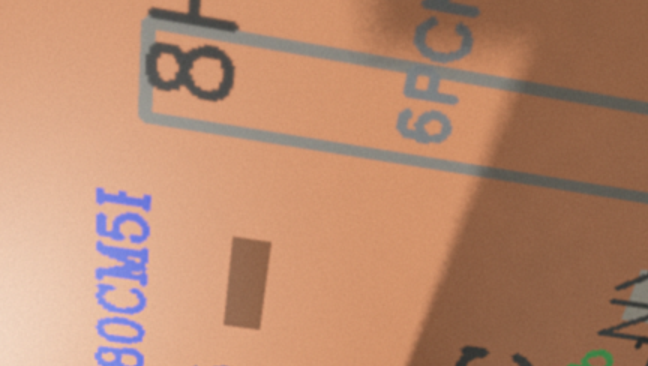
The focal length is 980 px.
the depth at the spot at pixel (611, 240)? 0.11 metres
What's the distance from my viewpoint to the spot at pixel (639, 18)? 0.096 metres
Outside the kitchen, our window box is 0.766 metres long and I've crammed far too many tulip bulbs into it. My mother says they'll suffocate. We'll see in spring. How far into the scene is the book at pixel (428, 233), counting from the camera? 0.111 metres
